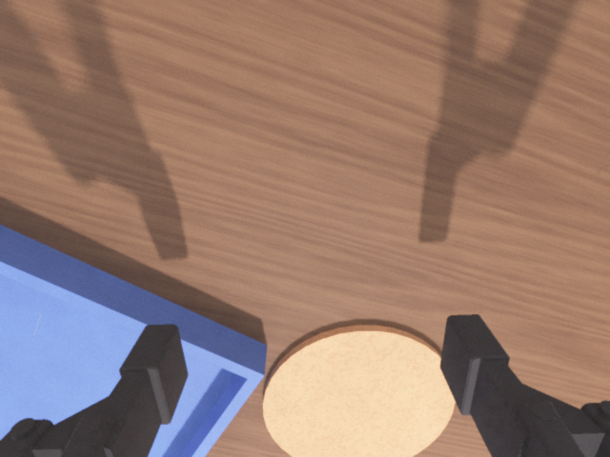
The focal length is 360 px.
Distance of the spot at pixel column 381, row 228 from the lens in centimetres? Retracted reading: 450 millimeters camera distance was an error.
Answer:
14 cm
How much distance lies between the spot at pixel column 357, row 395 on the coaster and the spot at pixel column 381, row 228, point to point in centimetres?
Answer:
8.2 cm
